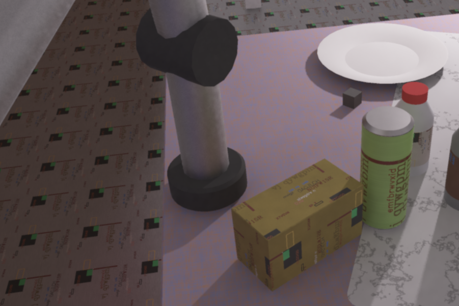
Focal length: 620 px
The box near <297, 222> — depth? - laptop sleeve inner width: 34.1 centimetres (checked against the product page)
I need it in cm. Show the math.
Actual span: about 14.9 cm
Edges: (238, 258), (358, 181)
Span in pixels = sqrt((358 - 238)^2 + (258 - 181)^2) = 143 px
Distance from the camera = focal length * actual span / span in pixels = 620 * 14.9 / 143 = 64.6 cm
